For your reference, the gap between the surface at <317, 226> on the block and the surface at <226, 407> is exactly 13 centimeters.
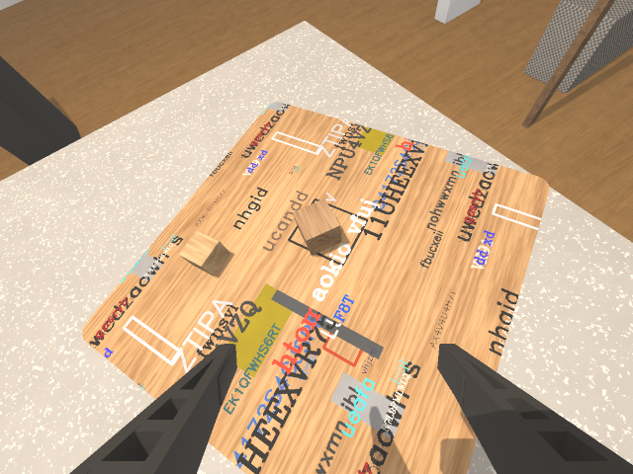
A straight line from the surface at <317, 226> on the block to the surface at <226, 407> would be 13 centimeters long.
